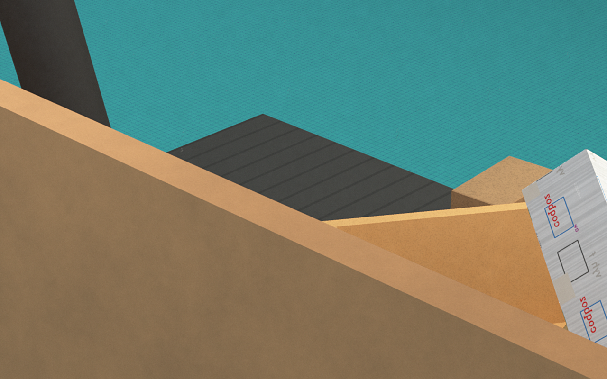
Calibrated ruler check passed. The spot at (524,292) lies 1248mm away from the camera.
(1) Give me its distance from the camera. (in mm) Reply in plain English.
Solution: 1248mm, as you mentioned.
